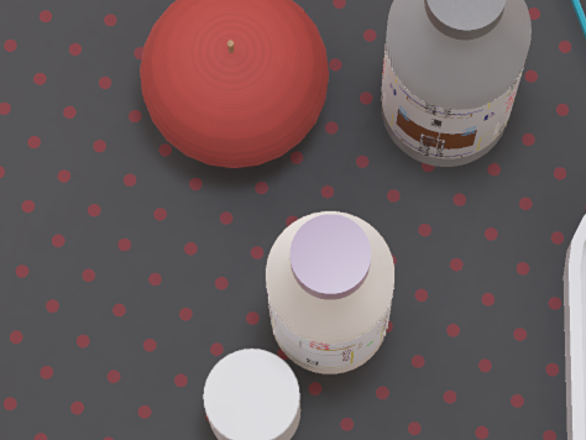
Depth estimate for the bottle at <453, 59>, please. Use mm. About 928 mm
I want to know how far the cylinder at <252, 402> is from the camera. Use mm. About 994 mm
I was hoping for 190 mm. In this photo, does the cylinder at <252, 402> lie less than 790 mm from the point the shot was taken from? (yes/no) No
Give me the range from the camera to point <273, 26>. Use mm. About 1000 mm
